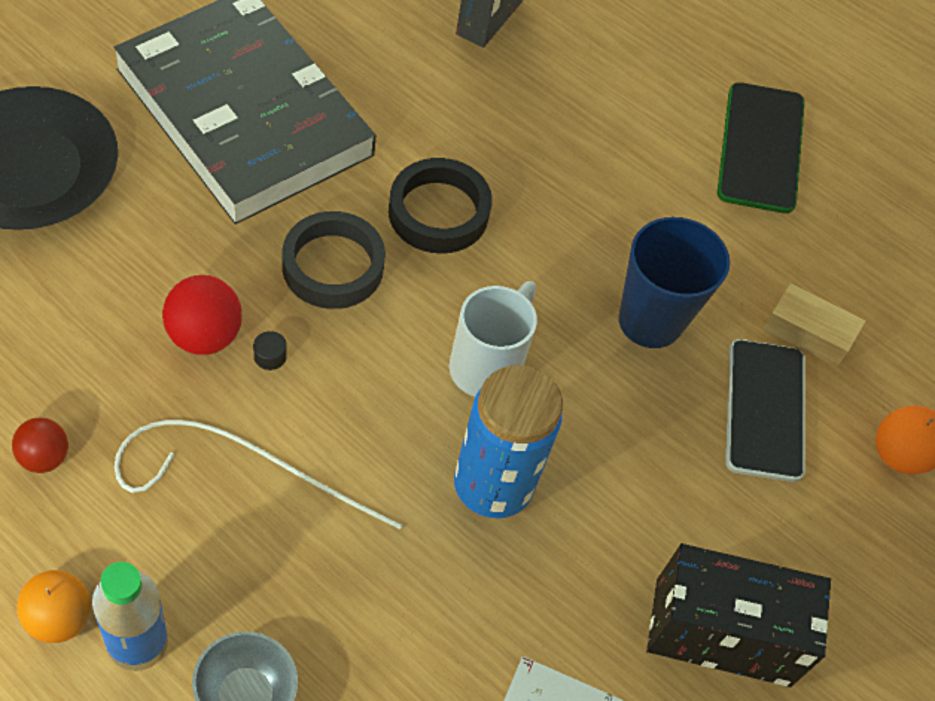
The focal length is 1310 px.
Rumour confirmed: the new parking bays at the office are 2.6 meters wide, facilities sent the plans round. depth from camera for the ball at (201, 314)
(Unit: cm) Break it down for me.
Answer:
True size ≈ 7.1 cm
Edge pixels: (163, 315), (241, 315)
Apparent size = 241 − 163 = 78 px
Depth = focal length × true size / apparent size = 1310 × 7.1 / 78 = 119.2 cm
